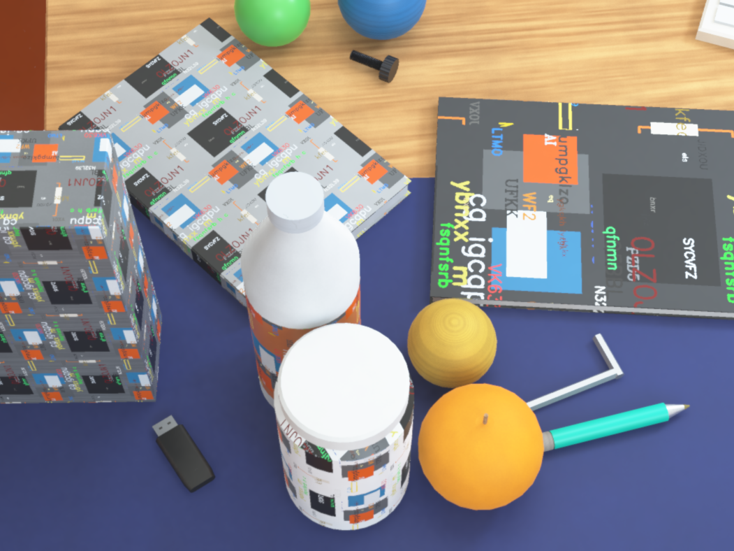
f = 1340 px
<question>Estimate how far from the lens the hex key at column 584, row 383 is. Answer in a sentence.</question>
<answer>Along the camera's viewing axis, the hex key at column 584, row 383 is 860 mm out.</answer>
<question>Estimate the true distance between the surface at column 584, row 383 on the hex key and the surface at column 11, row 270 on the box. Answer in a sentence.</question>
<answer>In the real scene, the surface at column 584, row 383 on the hex key and the surface at column 11, row 270 on the box are separated by 367 mm, point to point.</answer>
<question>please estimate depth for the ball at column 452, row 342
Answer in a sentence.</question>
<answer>Seen from the camera, the ball at column 452, row 342 lies at a depth of 821 mm.</answer>
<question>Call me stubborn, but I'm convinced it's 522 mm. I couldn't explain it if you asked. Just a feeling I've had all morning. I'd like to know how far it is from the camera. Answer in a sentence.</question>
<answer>The ball at column 452, row 342 is at a depth of 821 mm.</answer>
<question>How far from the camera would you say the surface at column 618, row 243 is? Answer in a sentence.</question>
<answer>The surface at column 618, row 243 is at a depth of 908 mm.</answer>
